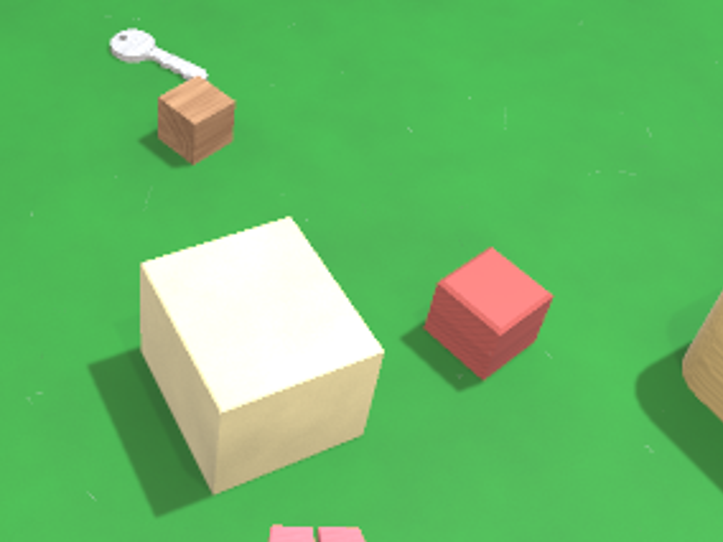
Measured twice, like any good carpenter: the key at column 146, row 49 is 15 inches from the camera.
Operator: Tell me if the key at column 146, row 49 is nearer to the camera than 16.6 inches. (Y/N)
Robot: Y
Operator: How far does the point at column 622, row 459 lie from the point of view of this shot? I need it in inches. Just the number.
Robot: 11.8
